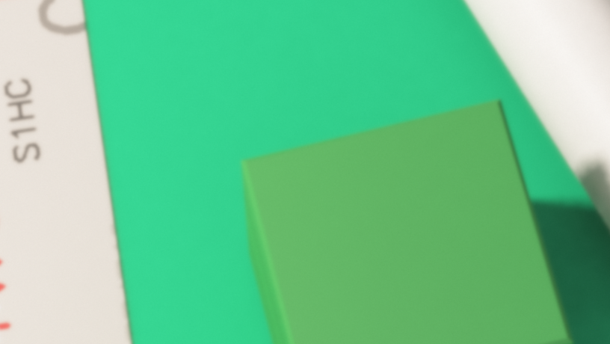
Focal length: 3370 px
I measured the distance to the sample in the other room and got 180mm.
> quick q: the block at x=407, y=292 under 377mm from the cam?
nope
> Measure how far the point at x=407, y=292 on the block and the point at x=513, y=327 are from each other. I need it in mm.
The 3D distance between the point at x=407, y=292 on the block and the point at x=513, y=327 comes to 19mm.
